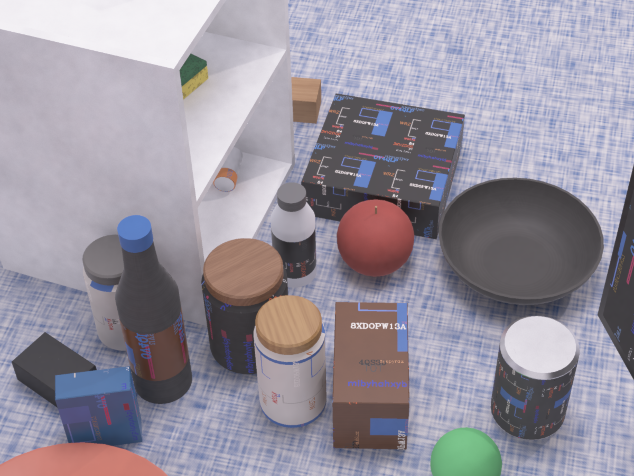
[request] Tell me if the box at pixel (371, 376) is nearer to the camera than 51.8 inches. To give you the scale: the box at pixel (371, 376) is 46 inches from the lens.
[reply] Yes
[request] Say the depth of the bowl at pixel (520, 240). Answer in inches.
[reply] 54.3 inches
